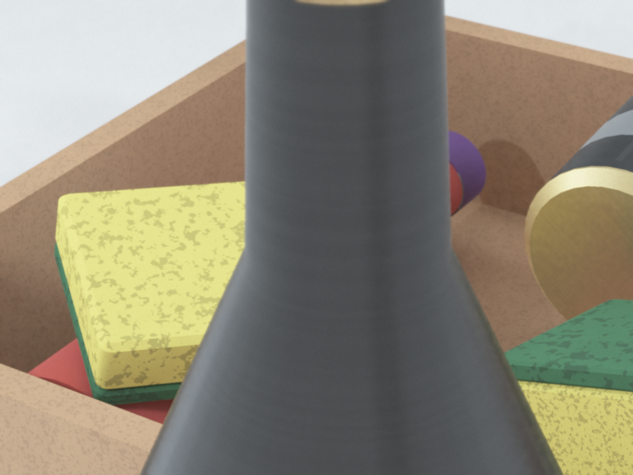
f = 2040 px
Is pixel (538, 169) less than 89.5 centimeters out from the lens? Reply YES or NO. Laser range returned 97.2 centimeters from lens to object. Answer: NO
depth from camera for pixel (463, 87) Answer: 97.6 centimeters
